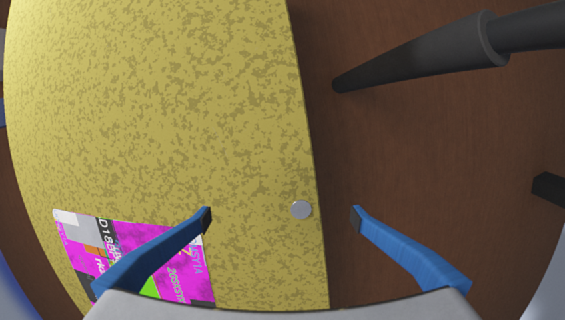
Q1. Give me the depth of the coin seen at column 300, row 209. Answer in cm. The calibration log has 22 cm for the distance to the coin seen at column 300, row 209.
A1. 22 centimetres

